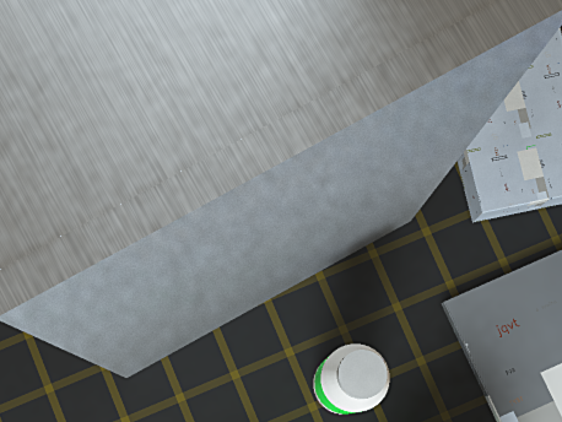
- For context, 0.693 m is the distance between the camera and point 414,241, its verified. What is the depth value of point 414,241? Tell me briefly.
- From what you told me, 0.693 m.
